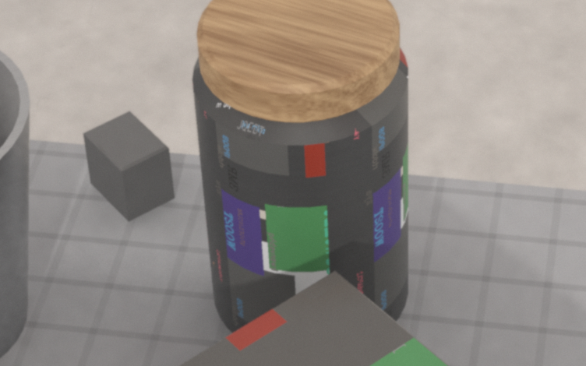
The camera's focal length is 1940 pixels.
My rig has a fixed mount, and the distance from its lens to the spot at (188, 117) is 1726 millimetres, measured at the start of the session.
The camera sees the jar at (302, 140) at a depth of 583 millimetres.
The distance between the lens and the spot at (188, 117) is 1726 millimetres.
